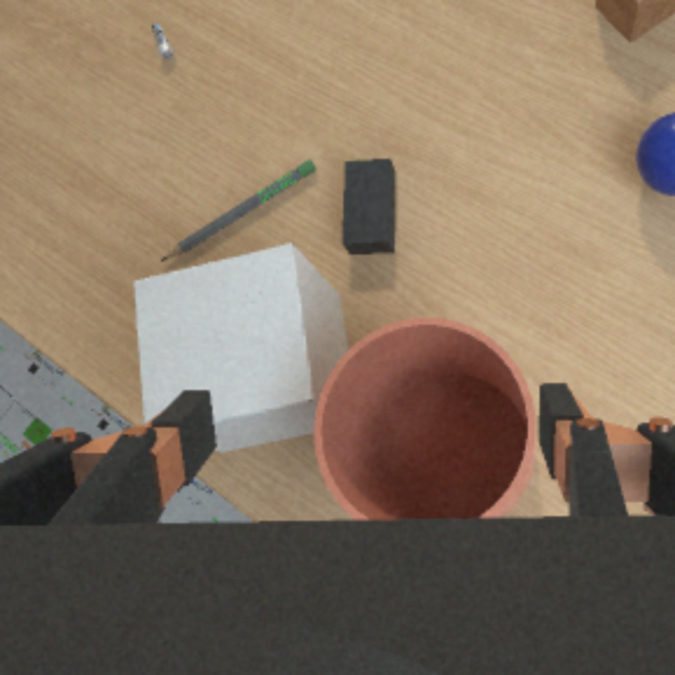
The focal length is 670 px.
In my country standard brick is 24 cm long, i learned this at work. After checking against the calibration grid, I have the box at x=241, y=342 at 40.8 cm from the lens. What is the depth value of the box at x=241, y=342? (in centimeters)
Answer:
40.8 cm
